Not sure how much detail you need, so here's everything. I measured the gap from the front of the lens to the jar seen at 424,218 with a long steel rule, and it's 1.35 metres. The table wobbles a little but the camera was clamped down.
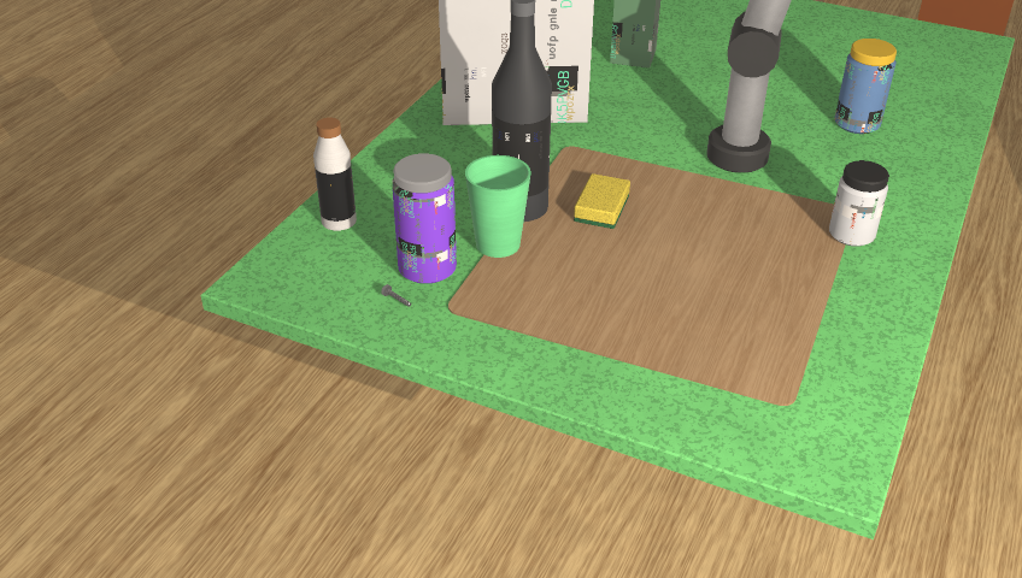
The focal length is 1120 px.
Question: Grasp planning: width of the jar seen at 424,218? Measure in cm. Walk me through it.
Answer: Distance = 135.0 cm (given)
Opposite edges: (394, 219), (455, 217)
Apparent span = √((455 − 394)² + (219 − 217)²) = 61 px
Actual span = distance × apparent span ÷ focal length = 135.0 × 61 ÷ 1120 = 7.4 cm
